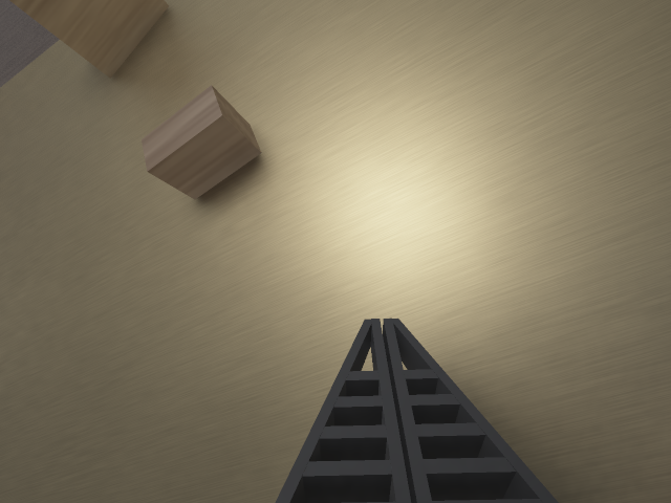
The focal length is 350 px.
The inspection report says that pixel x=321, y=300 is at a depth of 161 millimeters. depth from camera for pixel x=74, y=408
Approx. 202 millimeters
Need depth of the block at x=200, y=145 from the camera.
Approx. 186 millimeters
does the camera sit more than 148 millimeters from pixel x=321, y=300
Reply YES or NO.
YES
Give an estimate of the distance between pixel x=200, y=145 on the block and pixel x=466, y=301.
Approx. 152 millimeters
